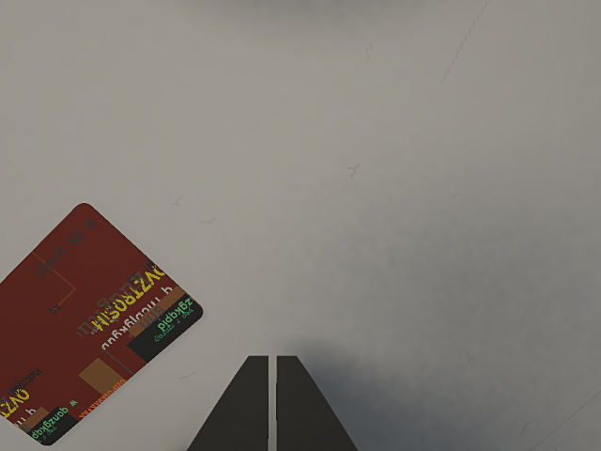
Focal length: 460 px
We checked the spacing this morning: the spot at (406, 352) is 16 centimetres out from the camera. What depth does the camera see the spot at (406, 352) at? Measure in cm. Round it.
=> 16 centimetres
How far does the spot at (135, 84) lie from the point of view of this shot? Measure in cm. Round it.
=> Around 13 centimetres
